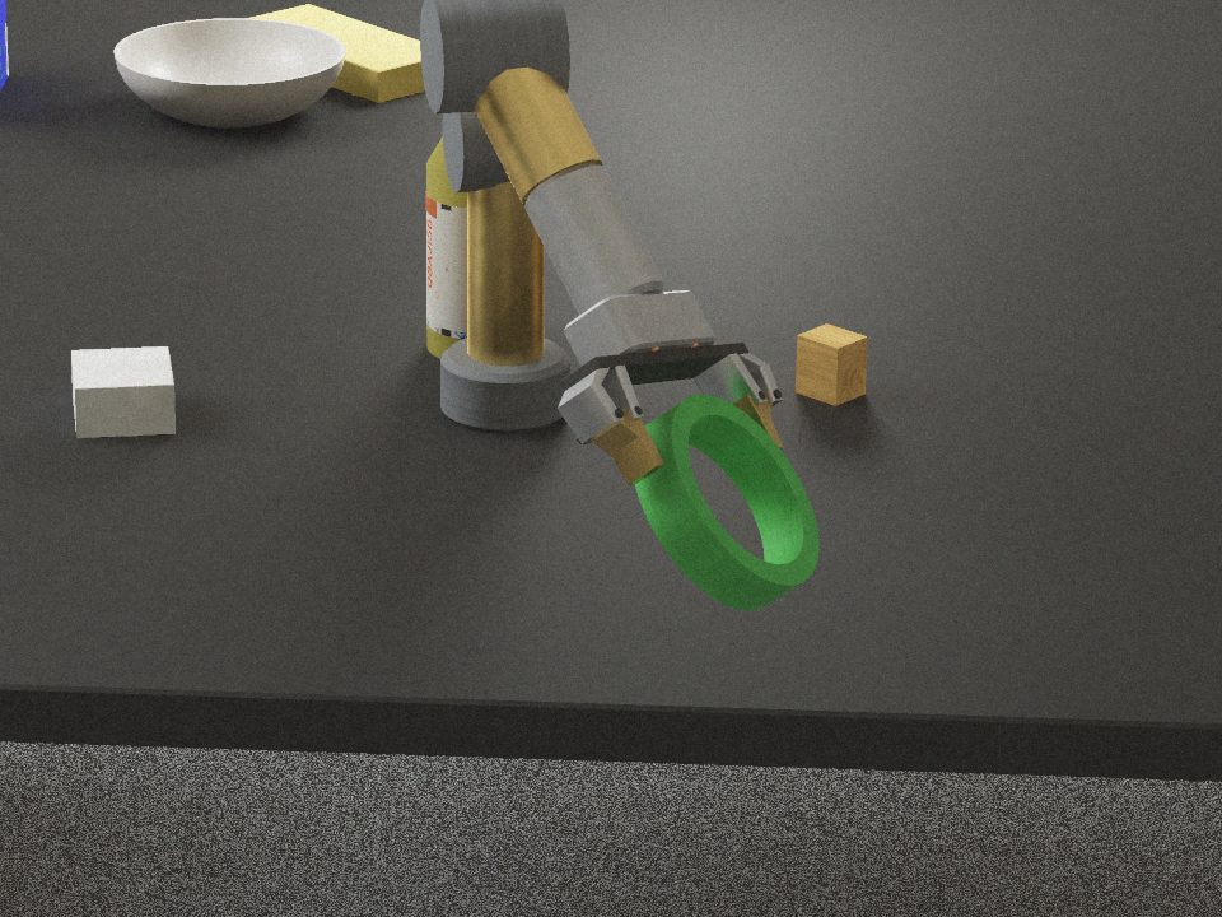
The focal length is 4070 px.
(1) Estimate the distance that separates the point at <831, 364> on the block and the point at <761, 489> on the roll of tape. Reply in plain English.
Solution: Just about 0.4 metres.
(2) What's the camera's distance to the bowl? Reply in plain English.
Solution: Its depth is about 2.75 metres.
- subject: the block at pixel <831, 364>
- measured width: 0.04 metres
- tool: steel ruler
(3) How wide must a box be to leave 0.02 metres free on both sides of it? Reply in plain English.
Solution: Going by the figure you gave, it's 0.08 metres.
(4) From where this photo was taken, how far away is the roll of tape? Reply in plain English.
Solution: 1.94 metres from the camera.
